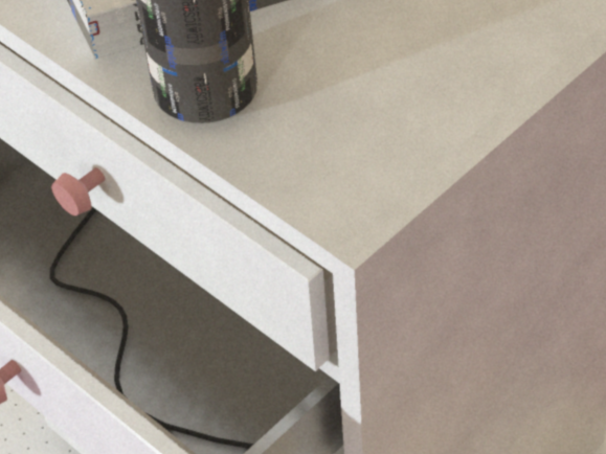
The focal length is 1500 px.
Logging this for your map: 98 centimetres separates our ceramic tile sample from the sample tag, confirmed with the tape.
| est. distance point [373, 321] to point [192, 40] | 18.8 centimetres |
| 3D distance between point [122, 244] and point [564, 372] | 35.7 centimetres |
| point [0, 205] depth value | 113.5 centimetres |
